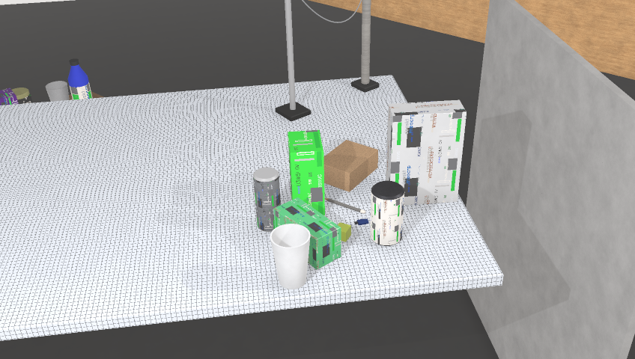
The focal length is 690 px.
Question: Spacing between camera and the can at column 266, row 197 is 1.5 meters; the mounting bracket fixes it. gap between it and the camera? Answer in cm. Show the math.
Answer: Distance ≈ 150.0 cm (your figure)
So the depth is 150.0 cm.
